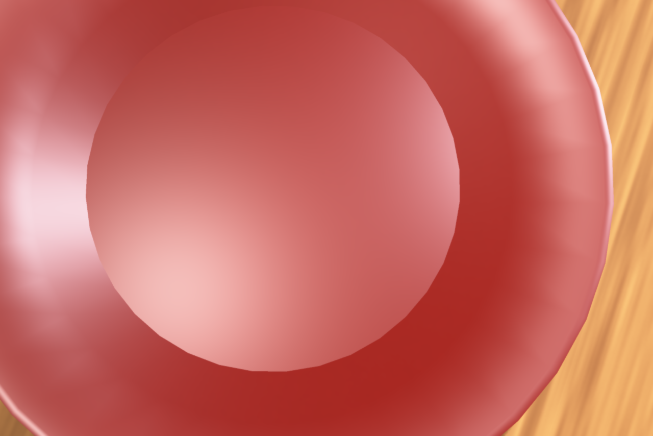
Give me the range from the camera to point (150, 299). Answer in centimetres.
36.4
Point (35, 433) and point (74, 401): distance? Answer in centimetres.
1.5
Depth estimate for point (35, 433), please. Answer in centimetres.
33.8
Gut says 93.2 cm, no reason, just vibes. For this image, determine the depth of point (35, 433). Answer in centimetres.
33.8
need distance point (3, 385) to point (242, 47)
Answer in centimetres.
13.7
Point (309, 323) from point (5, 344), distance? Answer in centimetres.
9.7
